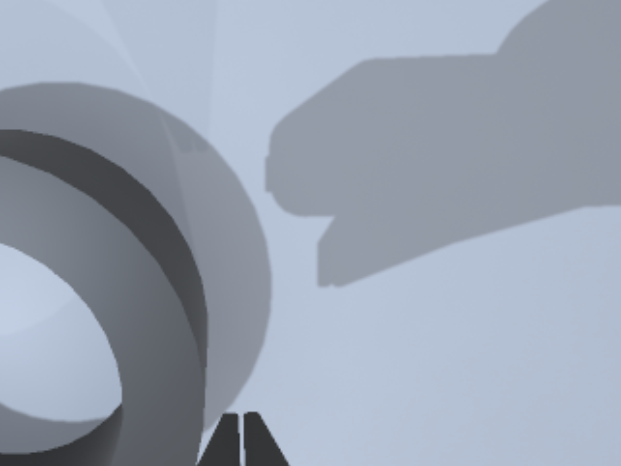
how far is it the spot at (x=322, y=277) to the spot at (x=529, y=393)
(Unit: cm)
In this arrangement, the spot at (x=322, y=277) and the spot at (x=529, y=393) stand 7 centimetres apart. That's given as 7 centimetres.
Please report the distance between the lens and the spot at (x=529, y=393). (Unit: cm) That's 23 centimetres.
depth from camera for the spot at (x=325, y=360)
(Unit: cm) The camera is 22 centimetres from the spot at (x=325, y=360).
